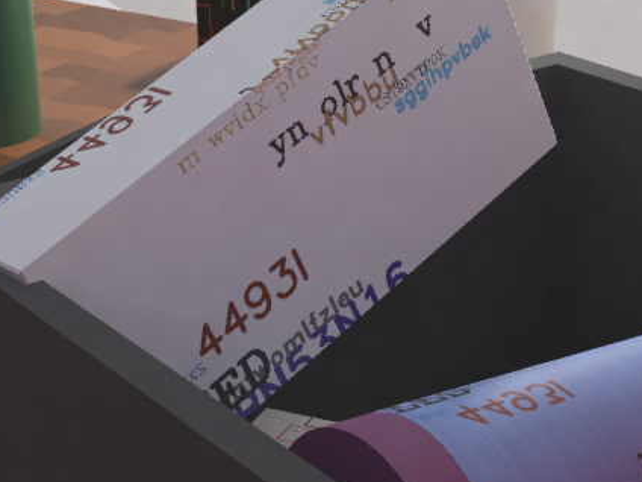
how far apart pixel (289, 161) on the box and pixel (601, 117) 162 mm
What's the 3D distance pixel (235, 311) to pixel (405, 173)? 69 mm
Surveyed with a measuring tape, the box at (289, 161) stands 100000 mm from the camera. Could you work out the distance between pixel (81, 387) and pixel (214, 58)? 126 mm
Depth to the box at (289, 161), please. It looks closer to 480 mm, so I'd double-check that 100000 mm.
